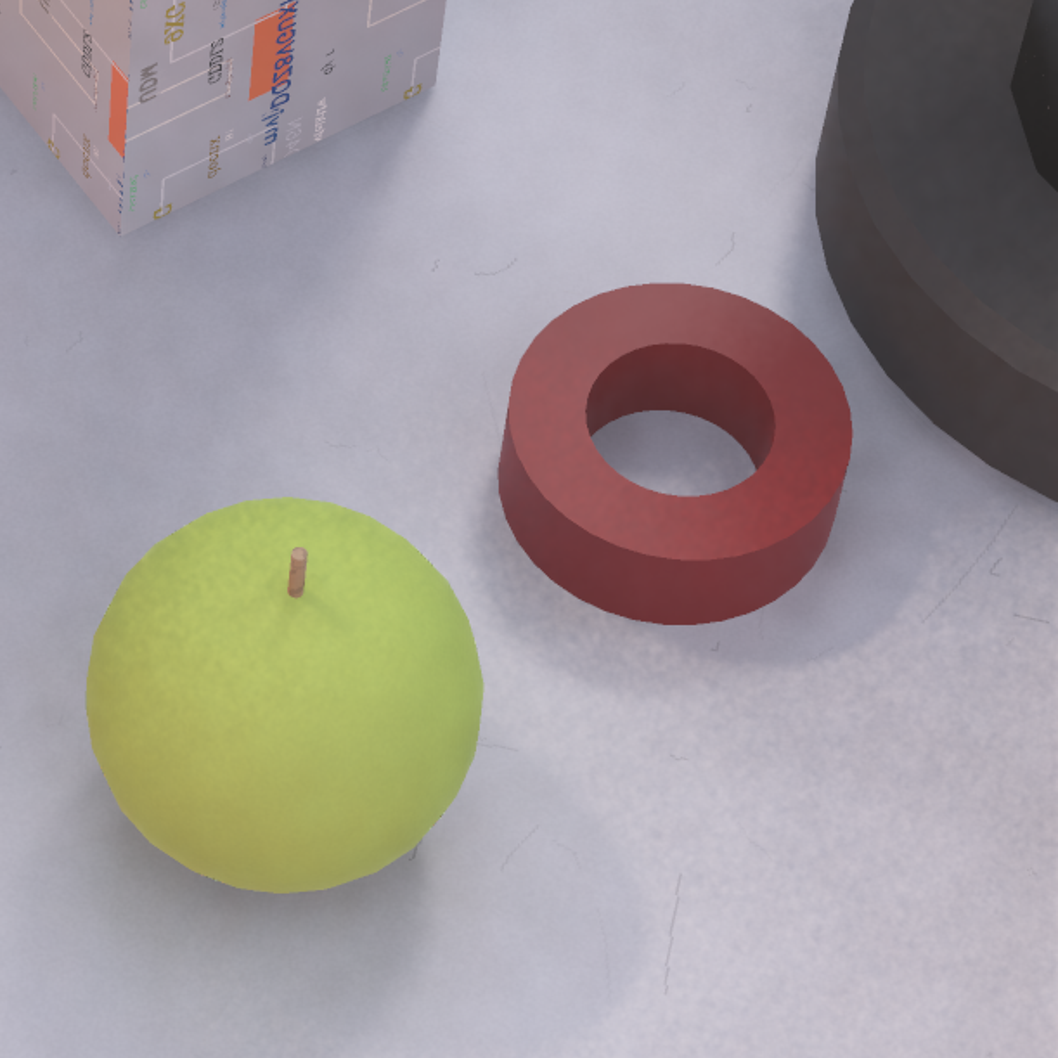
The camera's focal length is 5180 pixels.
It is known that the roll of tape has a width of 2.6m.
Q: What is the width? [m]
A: 2.6m can't be right. It looks like about 0.057m.
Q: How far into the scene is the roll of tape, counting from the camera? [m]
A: Roughly 0.857m.
